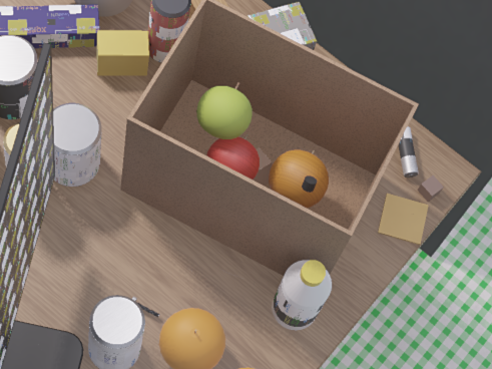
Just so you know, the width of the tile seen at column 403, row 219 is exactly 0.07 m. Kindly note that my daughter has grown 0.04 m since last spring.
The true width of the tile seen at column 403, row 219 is 0.07 m.
